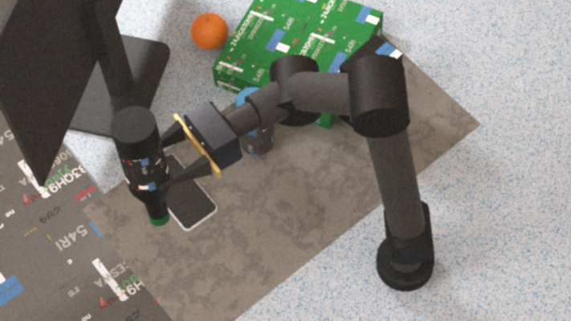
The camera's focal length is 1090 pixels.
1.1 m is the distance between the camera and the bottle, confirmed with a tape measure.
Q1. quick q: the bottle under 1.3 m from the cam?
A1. yes

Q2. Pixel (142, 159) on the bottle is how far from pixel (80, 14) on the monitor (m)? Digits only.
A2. 0.3

